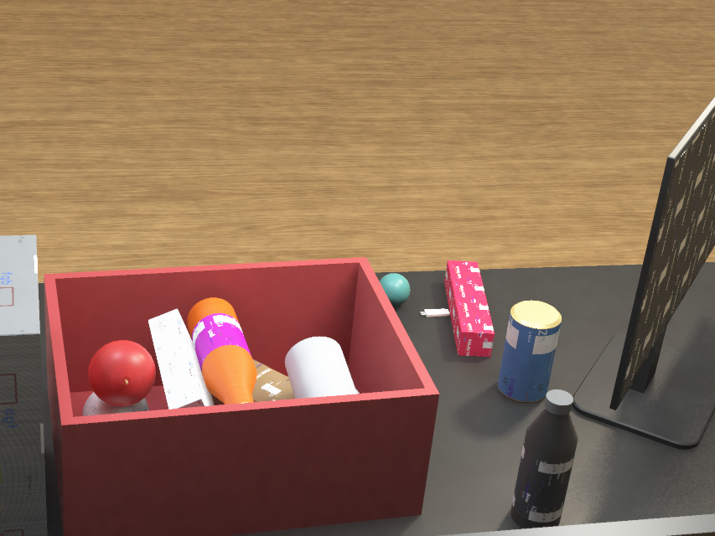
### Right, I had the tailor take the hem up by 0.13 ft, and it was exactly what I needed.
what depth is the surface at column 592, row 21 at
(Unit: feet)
16.5 ft.

